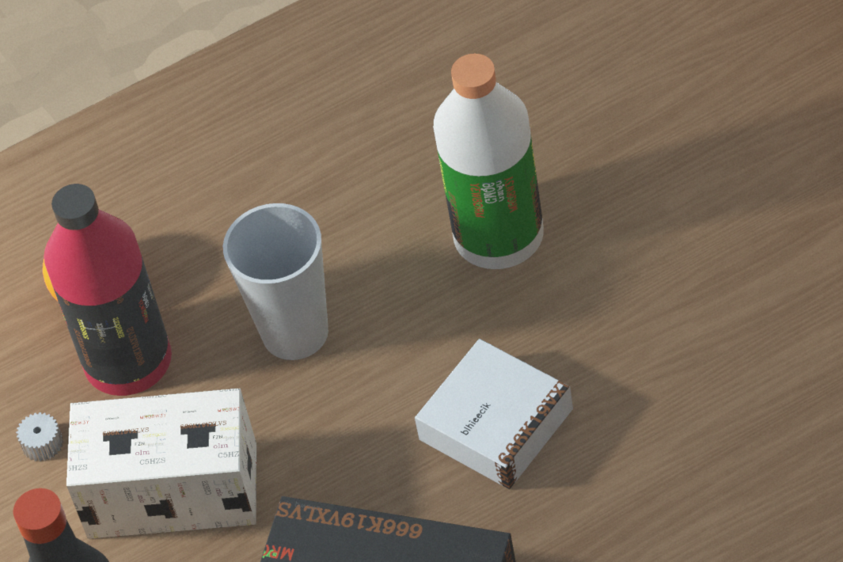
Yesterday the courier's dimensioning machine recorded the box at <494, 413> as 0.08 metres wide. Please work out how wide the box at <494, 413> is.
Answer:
0.08 metres
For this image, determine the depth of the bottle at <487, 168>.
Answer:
2.02 metres
